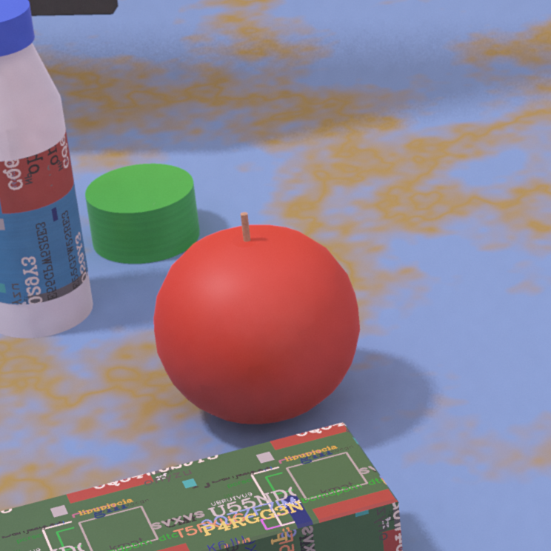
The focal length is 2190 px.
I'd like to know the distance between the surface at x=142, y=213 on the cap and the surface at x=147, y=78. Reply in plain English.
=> Straight line: 191 mm.
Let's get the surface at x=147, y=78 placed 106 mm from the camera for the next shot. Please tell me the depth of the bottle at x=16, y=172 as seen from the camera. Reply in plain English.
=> About 811 mm.
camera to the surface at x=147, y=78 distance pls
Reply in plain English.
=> Maybe 1055 mm.
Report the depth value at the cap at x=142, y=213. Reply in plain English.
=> I'd estimate 878 mm.
